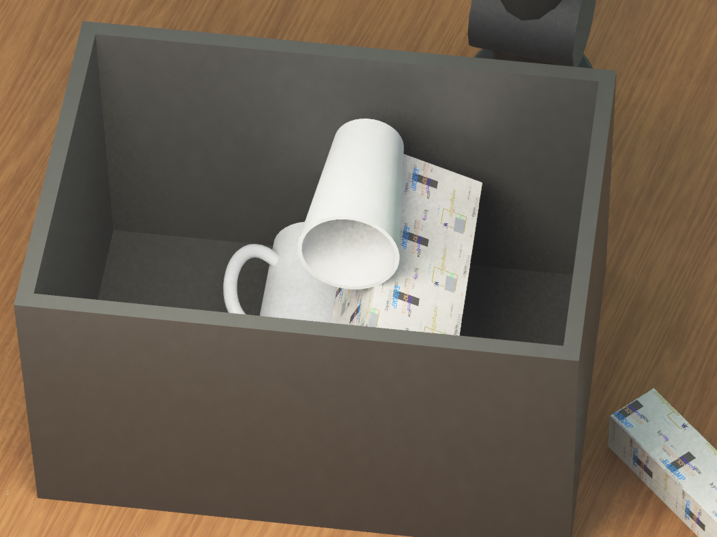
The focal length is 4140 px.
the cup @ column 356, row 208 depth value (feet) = 9.3
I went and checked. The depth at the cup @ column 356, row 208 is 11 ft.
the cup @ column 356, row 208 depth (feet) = 11
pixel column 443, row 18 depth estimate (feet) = 12.5
